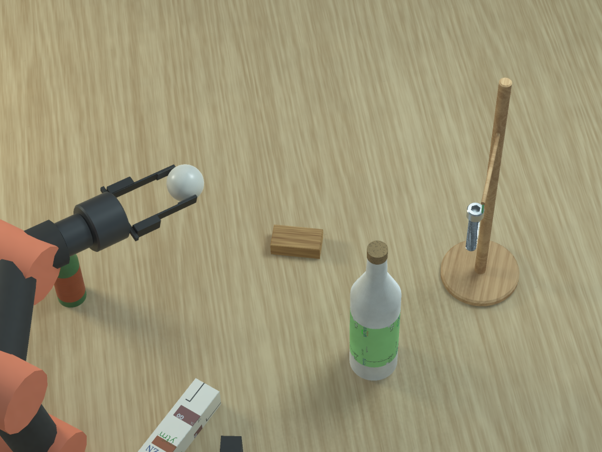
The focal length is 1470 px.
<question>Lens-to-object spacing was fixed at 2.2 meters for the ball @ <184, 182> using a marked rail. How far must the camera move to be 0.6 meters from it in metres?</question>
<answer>That comes to 1.6 meters.</answer>
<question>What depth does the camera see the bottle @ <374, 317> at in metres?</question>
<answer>2.17 meters.</answer>
